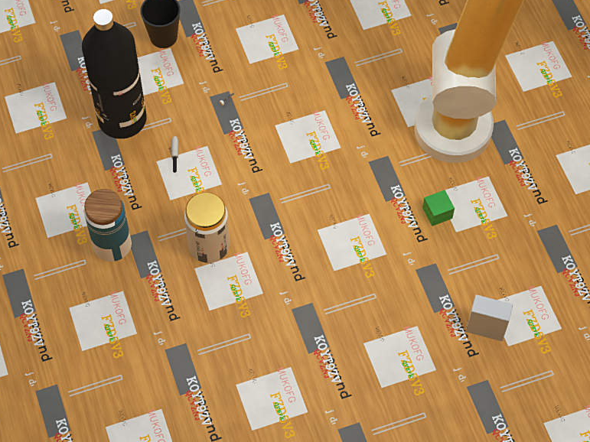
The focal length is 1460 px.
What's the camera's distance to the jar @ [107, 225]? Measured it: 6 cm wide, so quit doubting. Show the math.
Physical span ≈ 6.0 cm (from the question)
Edge pixels: (88, 230), (126, 220)
Span in pixels = √((126 − 88)² + (230 − 220)²) = 39 px
Depth = focal length × physical span ÷ span in pixels = 1460 × 6.0 ÷ 39 = 224.6 cm
